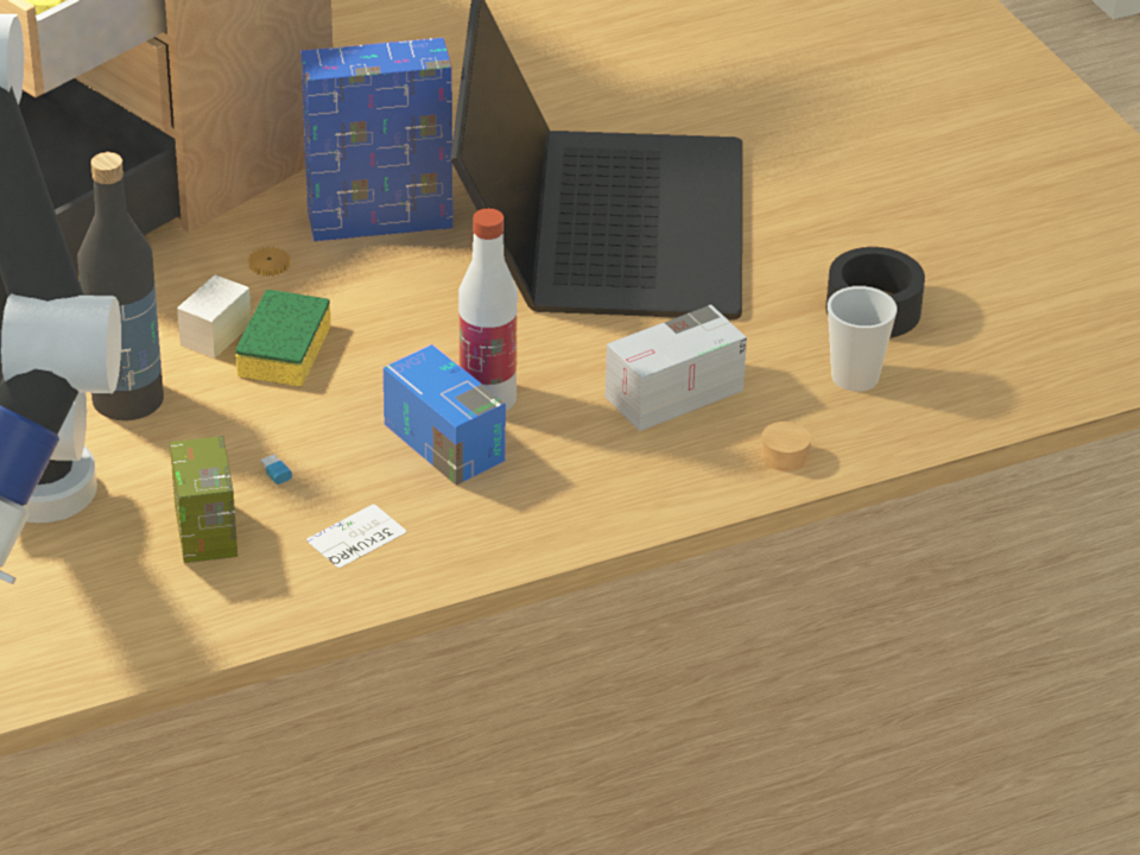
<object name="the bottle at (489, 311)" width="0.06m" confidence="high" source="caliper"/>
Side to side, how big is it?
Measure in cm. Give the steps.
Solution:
Real size ≈ 6.0 cm (given)
So the width is 6.0 cm.
